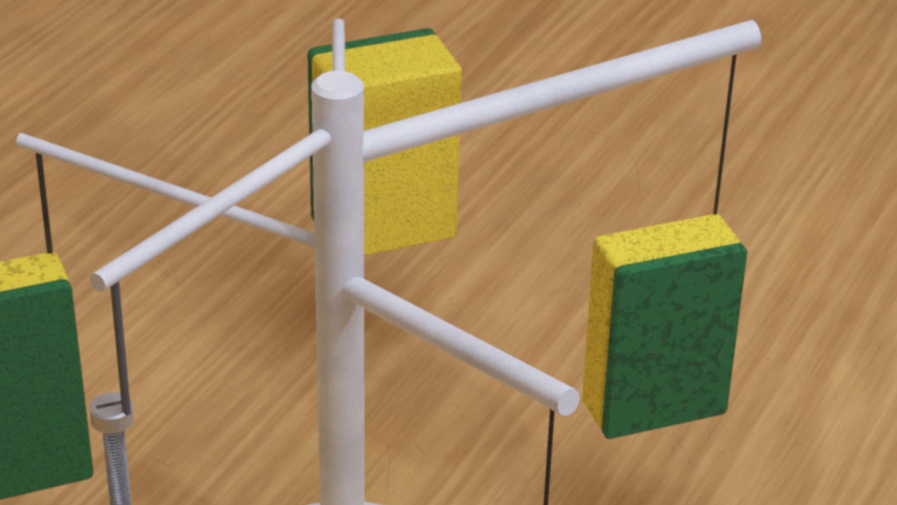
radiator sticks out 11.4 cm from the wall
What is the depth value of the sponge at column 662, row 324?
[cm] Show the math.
Real span ≈ 6.4 cm
Endpoints: (587, 321), (737, 332)
Span in the image = √((737 - 587)² + (332 - 321)²) = 150 px
Focal length ≈ 2080 px
Distance from the camera = focal length · real span / span in the image = 2080 · 6.4 / 150 = 88.7 cm
